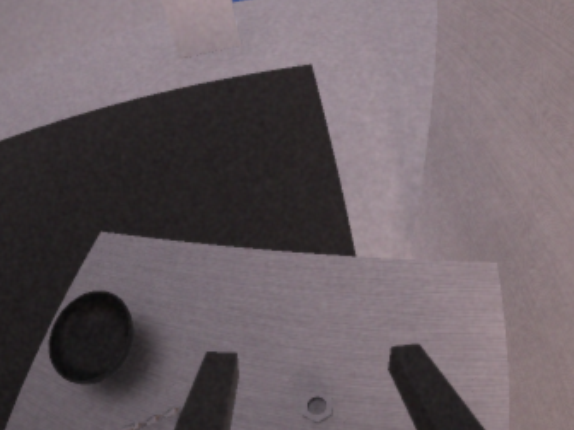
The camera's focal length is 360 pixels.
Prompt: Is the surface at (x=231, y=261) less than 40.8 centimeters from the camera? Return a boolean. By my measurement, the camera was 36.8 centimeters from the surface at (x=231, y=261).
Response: True.

